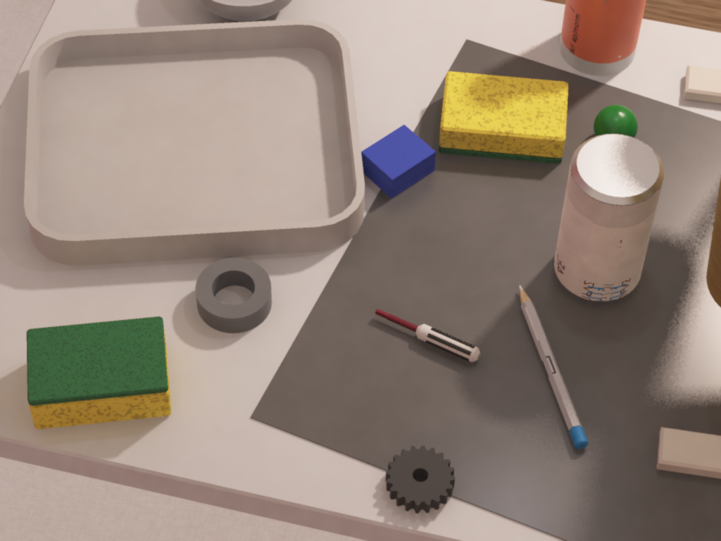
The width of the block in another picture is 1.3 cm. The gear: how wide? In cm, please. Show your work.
Depth ≈ 119.4 cm
Endpoints: (386, 479), (454, 479)
Size in the image = 454 − 386 = 68 px
Focal length ≈ 1740 px
Physical size = depth × size in the image / focal length = 119.4 × 68 / 1740 = 4.7 cm
